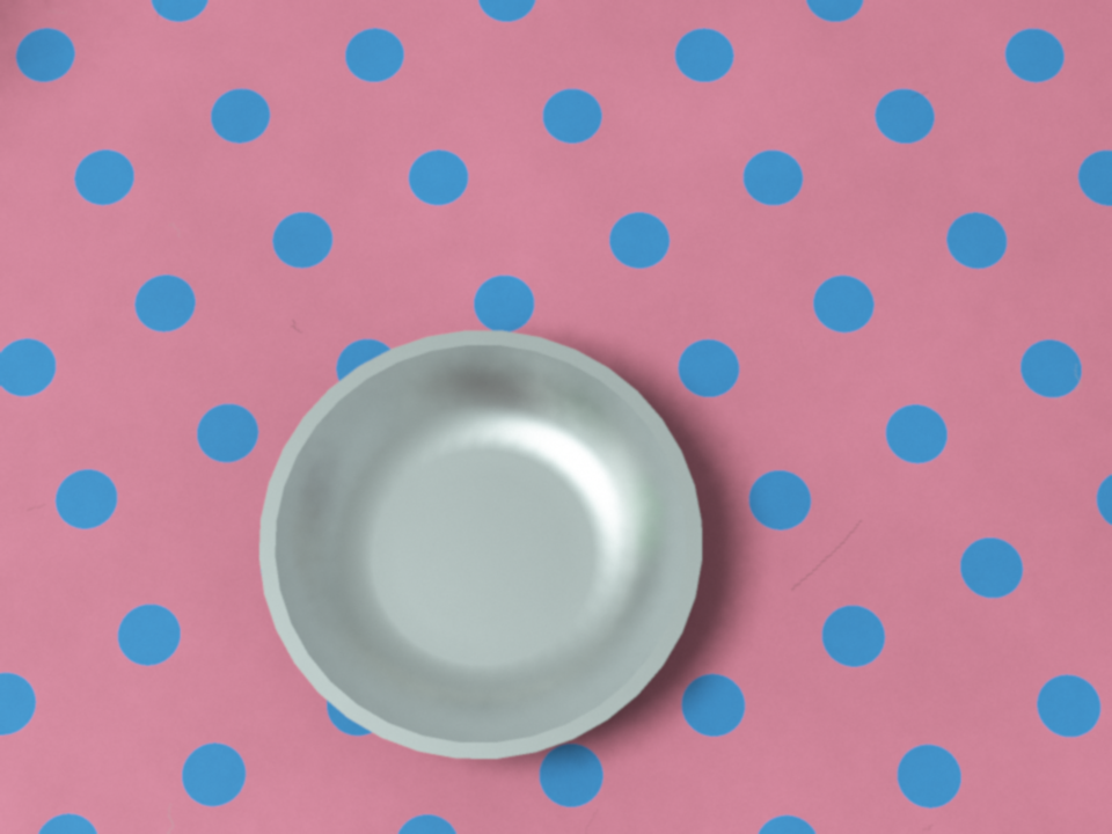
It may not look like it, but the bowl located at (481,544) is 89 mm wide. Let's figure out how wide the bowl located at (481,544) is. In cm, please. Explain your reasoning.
Real size = 8.9 cm, as given
Answer: 8.9 cm
